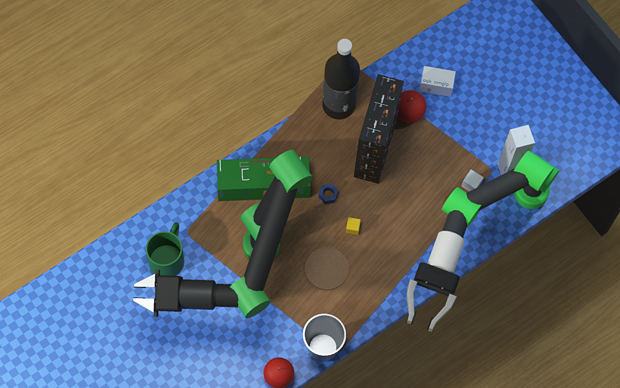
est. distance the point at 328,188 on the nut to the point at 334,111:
18 centimetres.
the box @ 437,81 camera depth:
350 centimetres.
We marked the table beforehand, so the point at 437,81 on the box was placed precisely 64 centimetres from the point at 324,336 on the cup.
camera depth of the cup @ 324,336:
332 centimetres.
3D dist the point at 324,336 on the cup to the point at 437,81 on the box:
64 centimetres.
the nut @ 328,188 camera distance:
343 centimetres.
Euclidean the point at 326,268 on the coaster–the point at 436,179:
32 centimetres.
